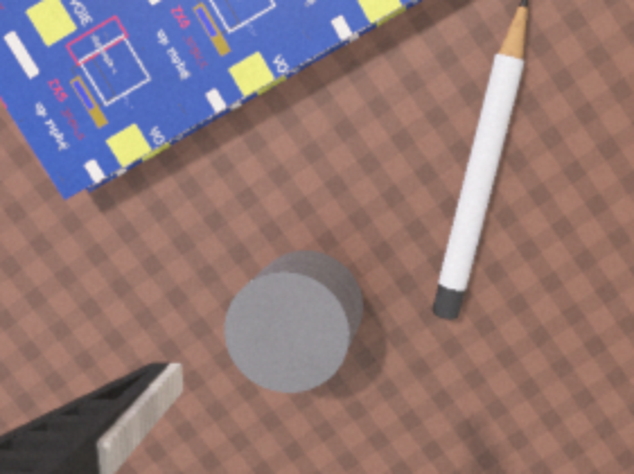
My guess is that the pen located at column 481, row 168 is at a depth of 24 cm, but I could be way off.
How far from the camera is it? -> 27.6 cm
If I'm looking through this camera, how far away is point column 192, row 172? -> 31.1 cm
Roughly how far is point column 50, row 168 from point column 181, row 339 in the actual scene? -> 8.4 cm
